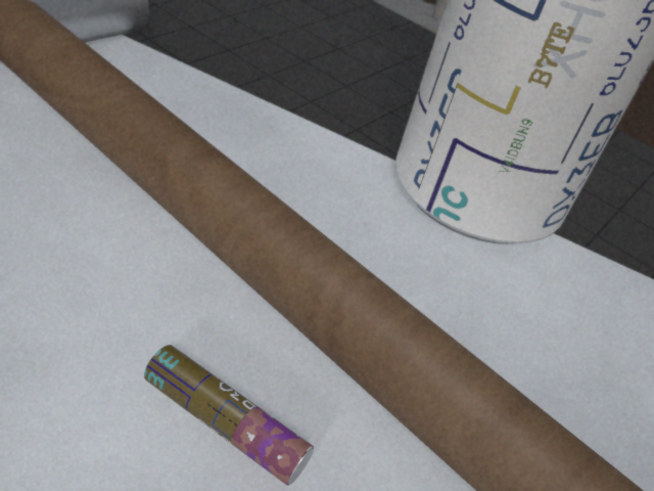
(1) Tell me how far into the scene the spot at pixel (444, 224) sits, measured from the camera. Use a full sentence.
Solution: The distance from the camera to the spot at pixel (444, 224) is 9.6 inches.
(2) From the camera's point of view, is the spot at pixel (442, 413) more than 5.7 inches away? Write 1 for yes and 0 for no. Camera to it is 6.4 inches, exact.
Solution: 1
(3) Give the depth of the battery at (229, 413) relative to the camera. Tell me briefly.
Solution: The battery at (229, 413) sits 6.4 inches from the camera.
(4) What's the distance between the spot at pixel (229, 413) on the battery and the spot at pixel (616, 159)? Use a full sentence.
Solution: Measured point to point, the spot at pixel (229, 413) on the battery and the spot at pixel (616, 159) are 9.1 inches apart.
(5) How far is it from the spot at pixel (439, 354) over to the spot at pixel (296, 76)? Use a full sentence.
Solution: Measured point to point, the spot at pixel (439, 354) and the spot at pixel (296, 76) are 7.1 inches apart.
